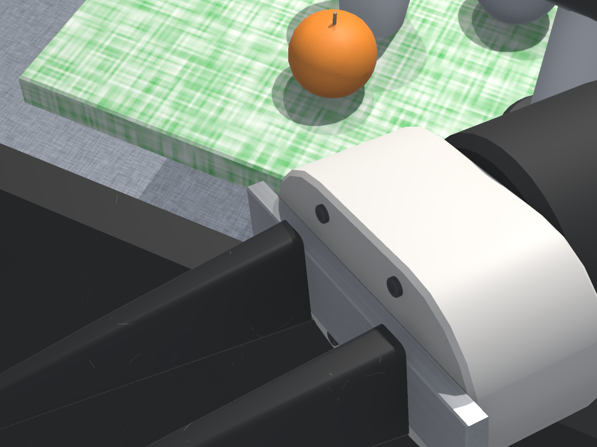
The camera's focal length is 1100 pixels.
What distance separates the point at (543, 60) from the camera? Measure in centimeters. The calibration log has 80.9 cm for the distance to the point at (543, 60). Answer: 80.9 cm
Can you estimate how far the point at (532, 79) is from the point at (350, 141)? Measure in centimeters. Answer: approx. 17.7 cm
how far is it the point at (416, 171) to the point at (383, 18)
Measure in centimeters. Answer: approx. 65.6 cm
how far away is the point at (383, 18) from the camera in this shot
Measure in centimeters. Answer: approx. 96.3 cm
